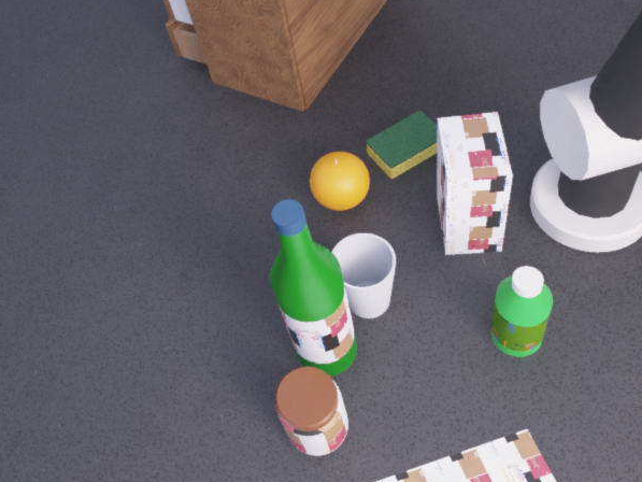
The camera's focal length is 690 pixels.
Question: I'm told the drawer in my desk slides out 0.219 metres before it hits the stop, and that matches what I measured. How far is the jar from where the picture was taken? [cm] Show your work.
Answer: Actual span: about 6.9 cm
Endpoints: (281, 421), (342, 400)
Apparent span = sqrt((342 - 281)^2 + (421 - 400)^2) = 65 px
Distance = focal length * actual span / apparent span = 690 * 6.9 / 65 = 73.2 cm
